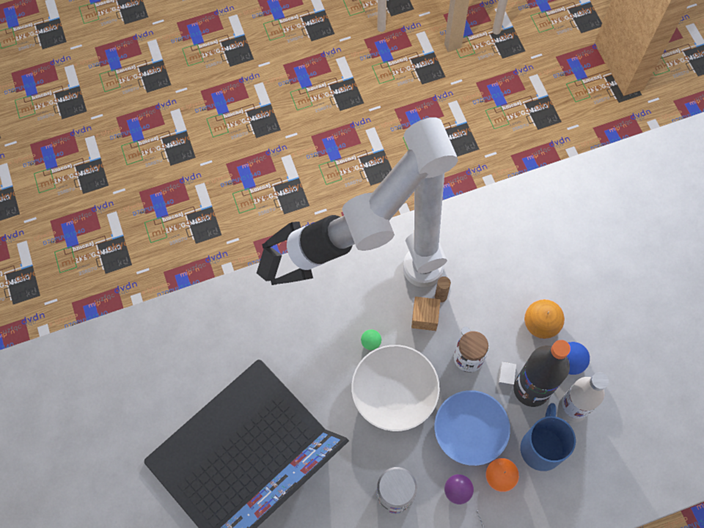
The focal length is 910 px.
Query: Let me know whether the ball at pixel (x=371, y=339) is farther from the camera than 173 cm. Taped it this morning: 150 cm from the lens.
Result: No
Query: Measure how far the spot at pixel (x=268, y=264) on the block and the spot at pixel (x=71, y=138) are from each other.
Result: Approx. 122 cm
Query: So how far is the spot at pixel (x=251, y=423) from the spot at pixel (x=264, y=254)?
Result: Approx. 32 cm
